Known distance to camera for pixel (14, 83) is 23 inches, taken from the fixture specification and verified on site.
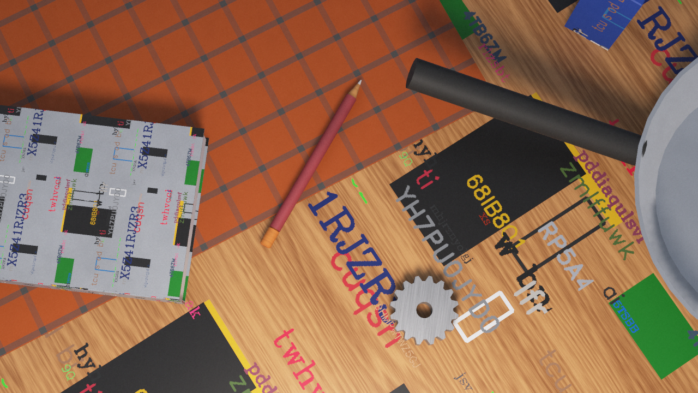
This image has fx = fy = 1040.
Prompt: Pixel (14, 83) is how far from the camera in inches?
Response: 23 inches

